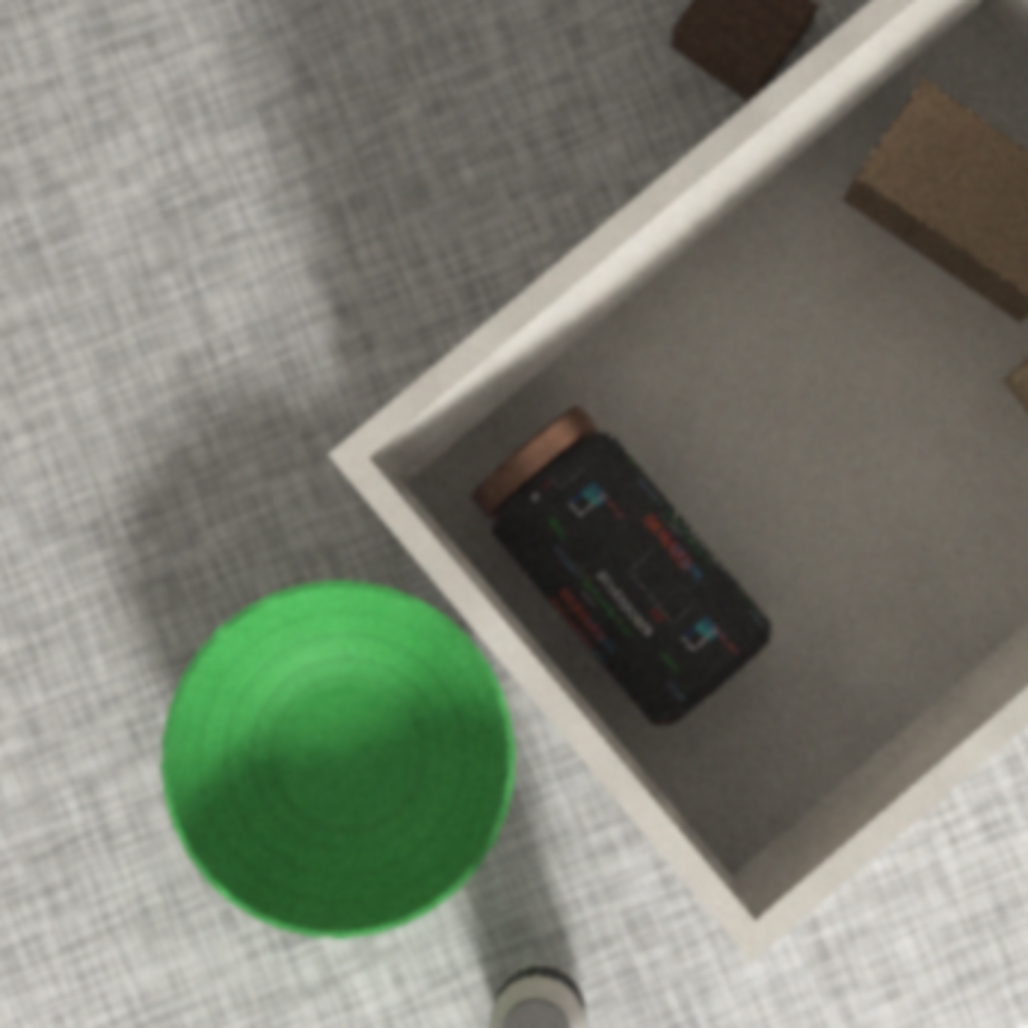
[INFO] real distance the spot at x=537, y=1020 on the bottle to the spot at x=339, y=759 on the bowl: 0.17 m.
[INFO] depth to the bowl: 1.39 m.
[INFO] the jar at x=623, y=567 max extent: 0.14 m.
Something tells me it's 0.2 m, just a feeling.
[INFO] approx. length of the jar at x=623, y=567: 0.14 m.
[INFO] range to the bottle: 1.28 m.
